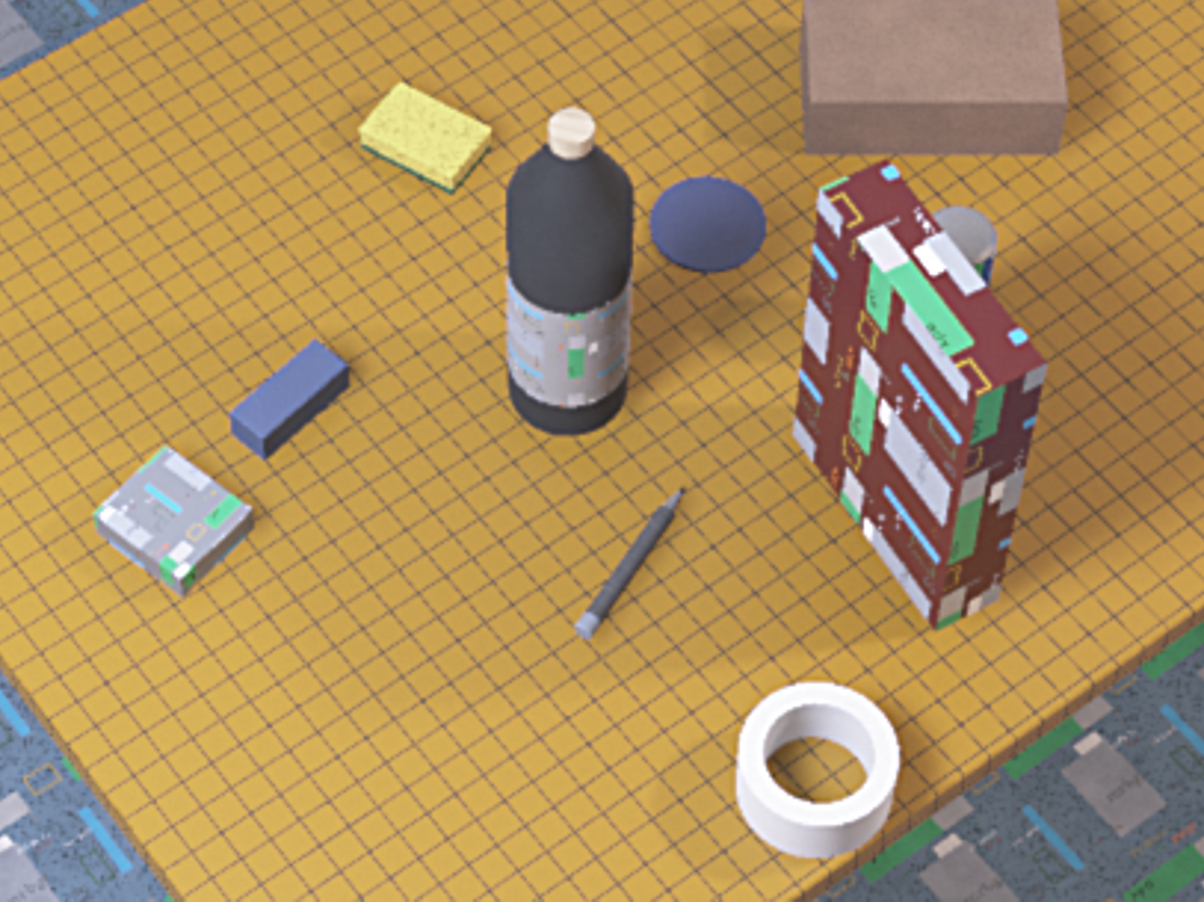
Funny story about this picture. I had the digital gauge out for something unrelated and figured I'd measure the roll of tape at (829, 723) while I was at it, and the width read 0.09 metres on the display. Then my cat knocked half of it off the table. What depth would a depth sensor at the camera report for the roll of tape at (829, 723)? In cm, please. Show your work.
Actual size = 9.0 cm (from the question)
Edges: (738, 770), (894, 770)
Size in pixels = 894 - 738 = 156 px
Focal length ≈ 3550 px
Distance from the camera = focal length · actual size / size in pixels = 3550 · 9.0 / 156 = 204.8 cm
